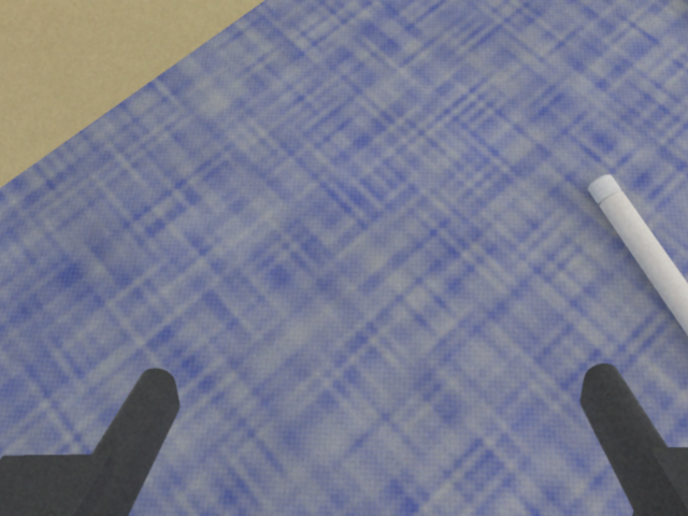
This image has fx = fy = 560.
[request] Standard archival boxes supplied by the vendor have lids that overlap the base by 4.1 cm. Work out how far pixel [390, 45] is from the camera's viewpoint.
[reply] About 27.3 cm.
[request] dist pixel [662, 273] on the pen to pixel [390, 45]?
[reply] About 16.3 cm.
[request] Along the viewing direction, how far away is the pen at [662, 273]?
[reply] About 21.2 cm.
